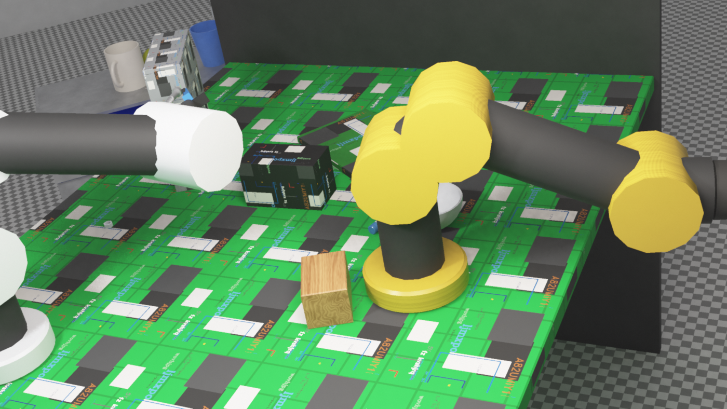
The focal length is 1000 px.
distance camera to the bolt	1.55m.
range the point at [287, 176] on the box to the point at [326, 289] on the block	0.32m.
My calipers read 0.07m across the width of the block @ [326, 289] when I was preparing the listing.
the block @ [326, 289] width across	0.07m.
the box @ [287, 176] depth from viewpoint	1.68m.
